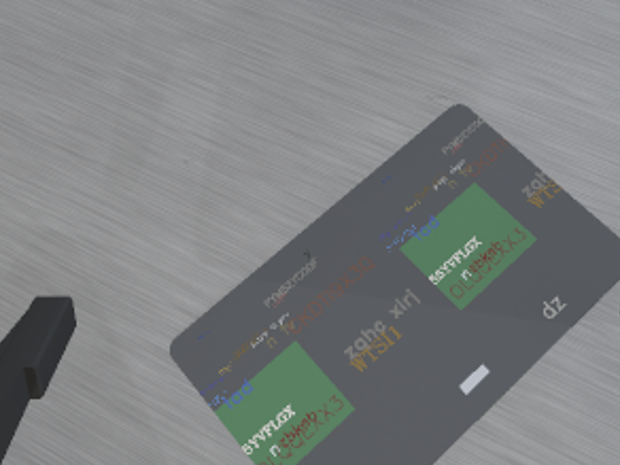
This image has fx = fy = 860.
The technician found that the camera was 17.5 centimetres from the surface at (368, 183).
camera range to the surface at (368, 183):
17.5 centimetres
